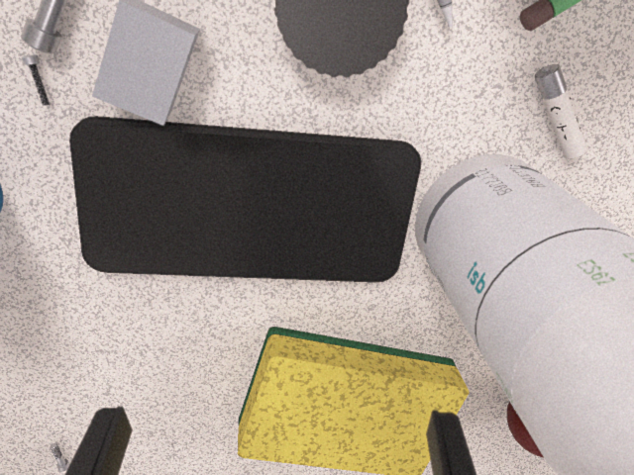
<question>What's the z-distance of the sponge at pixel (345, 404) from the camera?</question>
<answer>26.9 cm</answer>
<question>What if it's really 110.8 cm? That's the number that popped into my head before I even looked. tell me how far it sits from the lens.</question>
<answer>26.9 cm</answer>
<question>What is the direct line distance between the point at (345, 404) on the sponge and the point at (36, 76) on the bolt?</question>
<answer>20.8 cm</answer>
